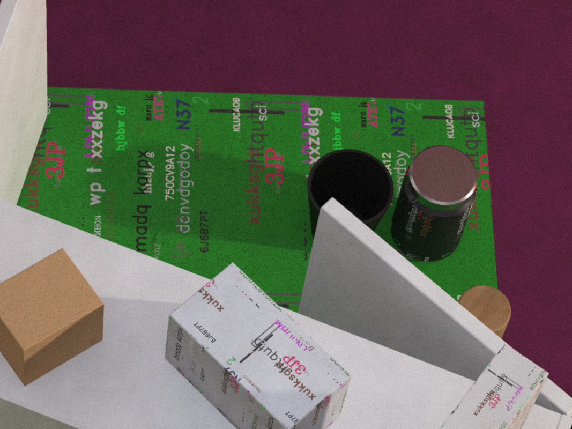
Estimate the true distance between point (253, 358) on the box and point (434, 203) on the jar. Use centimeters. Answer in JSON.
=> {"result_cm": 44}
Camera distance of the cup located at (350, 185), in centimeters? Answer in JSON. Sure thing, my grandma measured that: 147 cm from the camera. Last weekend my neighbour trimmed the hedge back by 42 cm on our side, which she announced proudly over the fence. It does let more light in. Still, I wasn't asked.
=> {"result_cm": 147}
